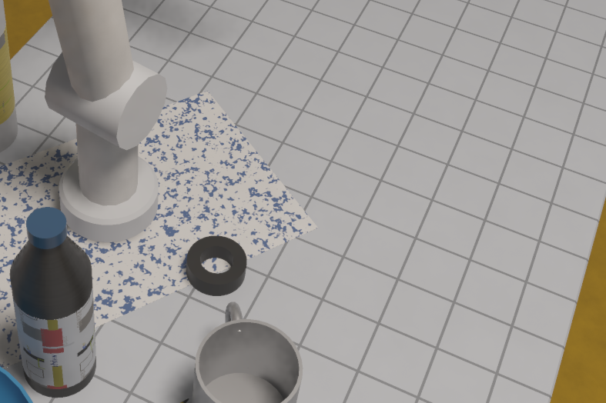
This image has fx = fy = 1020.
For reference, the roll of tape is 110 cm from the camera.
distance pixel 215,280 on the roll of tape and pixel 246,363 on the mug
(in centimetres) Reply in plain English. I get 10.6 centimeters.
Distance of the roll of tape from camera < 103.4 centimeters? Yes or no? No
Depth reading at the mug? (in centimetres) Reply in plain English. That's 102.8 centimeters.
